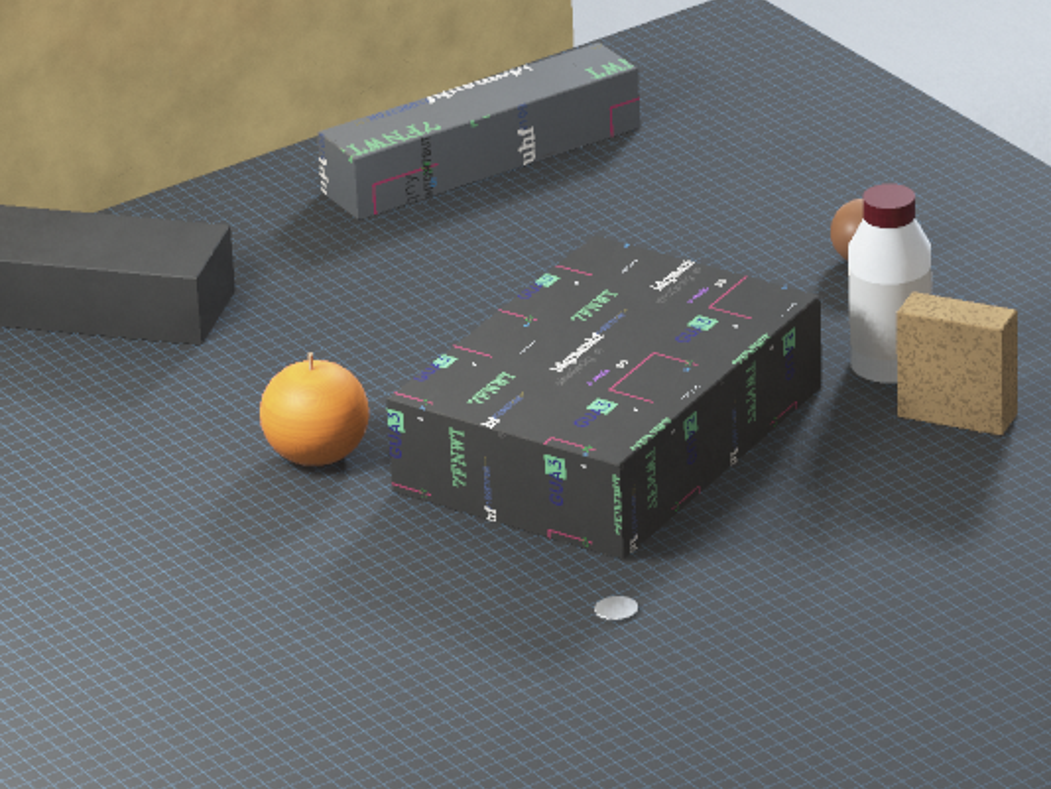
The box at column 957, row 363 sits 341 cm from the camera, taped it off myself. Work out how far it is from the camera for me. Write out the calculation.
Depth ≈ 341.0 cm (as stated)
Answer: 341.0 cm
